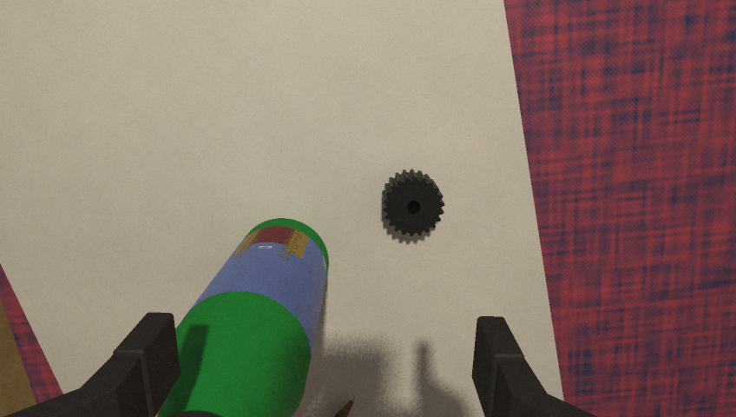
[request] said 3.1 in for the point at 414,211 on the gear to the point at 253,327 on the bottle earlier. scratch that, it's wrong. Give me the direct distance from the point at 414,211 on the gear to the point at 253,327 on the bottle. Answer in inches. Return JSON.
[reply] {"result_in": 4.6}
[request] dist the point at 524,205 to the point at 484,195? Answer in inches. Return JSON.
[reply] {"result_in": 0.9}
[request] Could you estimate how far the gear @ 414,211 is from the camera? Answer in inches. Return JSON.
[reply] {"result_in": 9.8}
